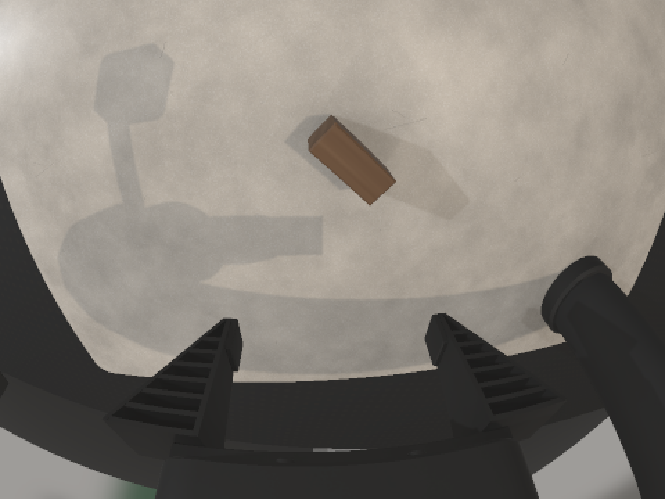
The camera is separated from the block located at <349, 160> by 16 centimeters.
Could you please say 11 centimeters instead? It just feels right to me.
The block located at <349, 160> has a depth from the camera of 16 centimeters.
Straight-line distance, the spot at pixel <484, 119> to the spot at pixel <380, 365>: 23.5 centimeters.
